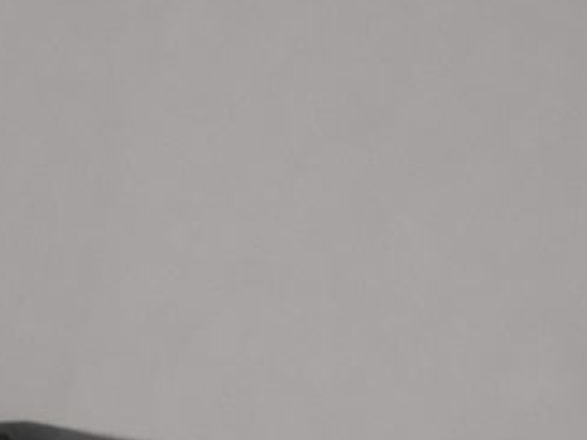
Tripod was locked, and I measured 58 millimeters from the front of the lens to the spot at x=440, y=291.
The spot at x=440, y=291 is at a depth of 58 millimeters.
